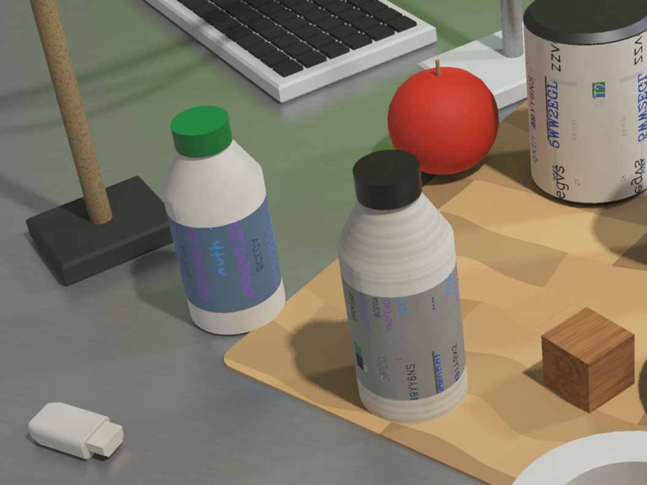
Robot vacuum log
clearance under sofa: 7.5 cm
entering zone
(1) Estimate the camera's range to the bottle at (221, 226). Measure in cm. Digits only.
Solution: 68.6
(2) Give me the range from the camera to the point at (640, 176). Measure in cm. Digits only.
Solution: 77.1
